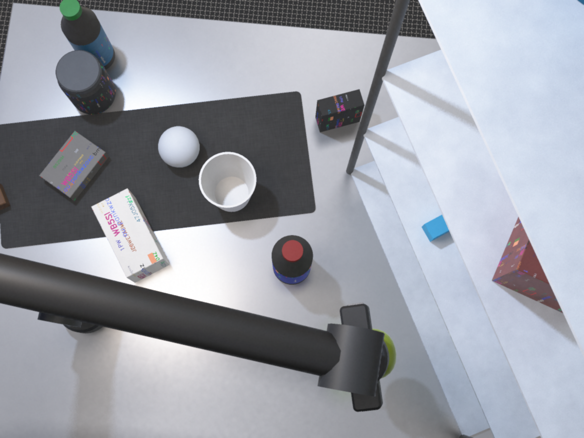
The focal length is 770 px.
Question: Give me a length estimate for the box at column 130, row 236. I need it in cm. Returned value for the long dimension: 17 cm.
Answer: 17 cm.

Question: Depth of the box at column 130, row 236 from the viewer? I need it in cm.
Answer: 149.7 cm from the camera.

